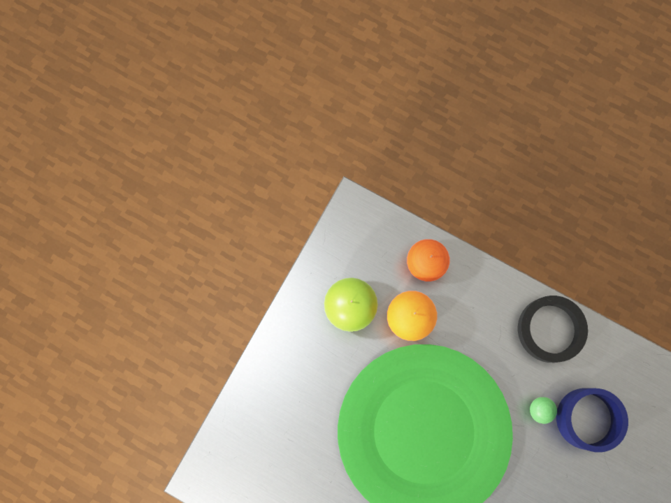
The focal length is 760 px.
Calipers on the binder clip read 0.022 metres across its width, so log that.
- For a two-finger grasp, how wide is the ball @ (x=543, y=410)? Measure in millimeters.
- 39 mm
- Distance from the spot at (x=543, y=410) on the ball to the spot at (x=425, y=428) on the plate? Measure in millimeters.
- 179 mm
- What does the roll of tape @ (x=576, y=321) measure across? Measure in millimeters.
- 107 mm
